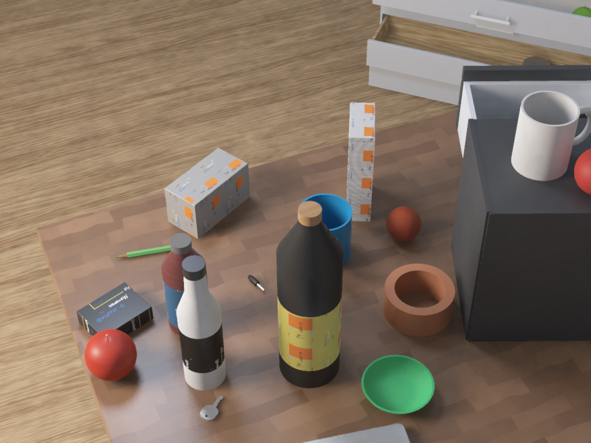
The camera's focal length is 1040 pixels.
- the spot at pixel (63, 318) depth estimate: 267 centimeters
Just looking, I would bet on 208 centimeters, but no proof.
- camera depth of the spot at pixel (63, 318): 267 centimeters
